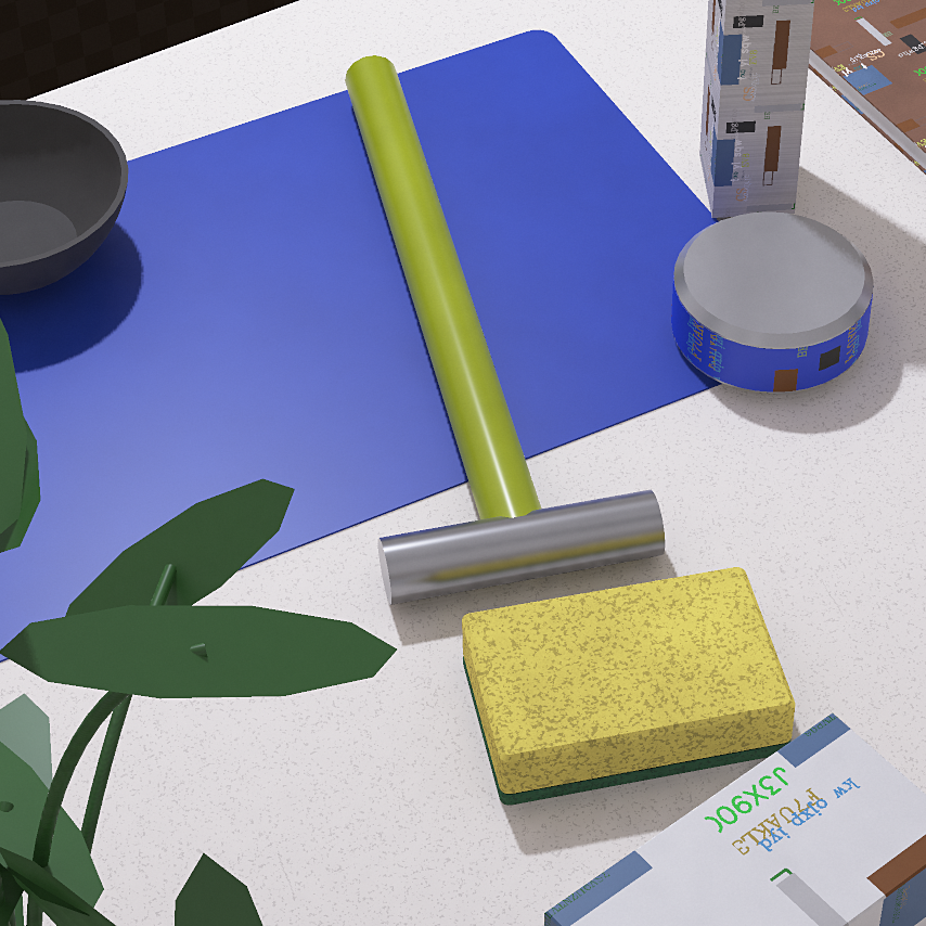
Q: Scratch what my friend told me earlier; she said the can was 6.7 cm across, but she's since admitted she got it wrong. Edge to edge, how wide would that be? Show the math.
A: Distance from the camera: about 112.5 cm
Edge pixels: (672, 295), (870, 309)
Apparent span = sqrt((870 - 672)^2 + (309 - 295)^2) = 198 px
Focal length: about 2670 px
Real span = distance from the camera * apparent span / focal length = 112.5 * 198 / 2670 = 8.3 cm
